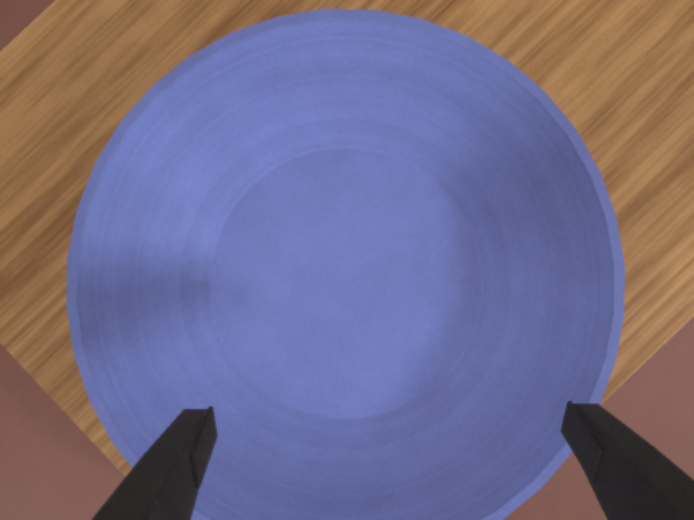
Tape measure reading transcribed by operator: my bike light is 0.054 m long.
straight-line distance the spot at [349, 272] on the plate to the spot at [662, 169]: 0.114 m.
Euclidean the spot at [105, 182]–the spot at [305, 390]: 0.09 m.
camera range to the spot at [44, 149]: 0.153 m.
